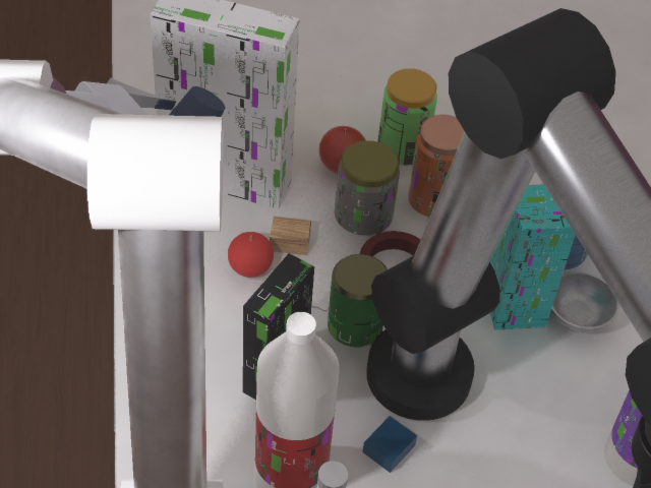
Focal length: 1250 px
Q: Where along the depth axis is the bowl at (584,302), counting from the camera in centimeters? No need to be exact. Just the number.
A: 170
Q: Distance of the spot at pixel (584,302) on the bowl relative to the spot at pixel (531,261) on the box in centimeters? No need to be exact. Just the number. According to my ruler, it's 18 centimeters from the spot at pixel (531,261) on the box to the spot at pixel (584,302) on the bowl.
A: 18
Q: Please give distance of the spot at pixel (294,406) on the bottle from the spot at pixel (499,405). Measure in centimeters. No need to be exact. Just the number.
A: 38
